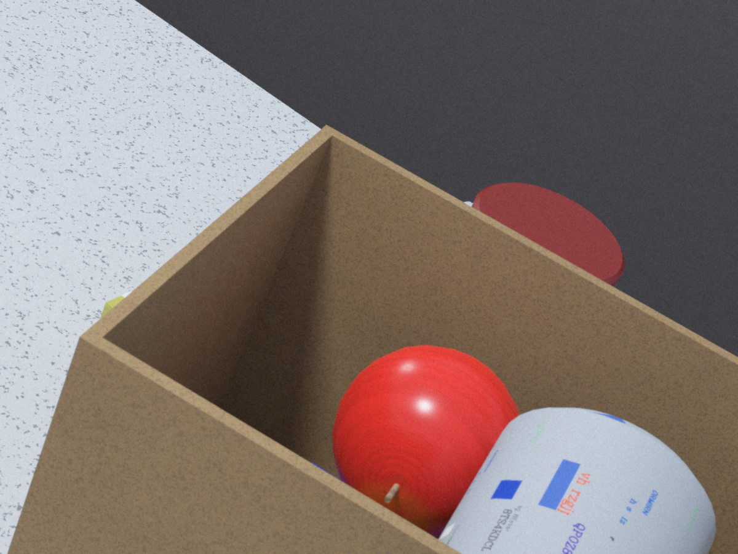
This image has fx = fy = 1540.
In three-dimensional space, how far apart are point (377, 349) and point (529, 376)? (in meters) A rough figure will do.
0.07 m
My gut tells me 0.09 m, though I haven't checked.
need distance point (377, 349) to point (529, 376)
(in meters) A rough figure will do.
0.07 m
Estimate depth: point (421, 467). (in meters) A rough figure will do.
0.59 m
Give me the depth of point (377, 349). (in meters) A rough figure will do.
0.7 m
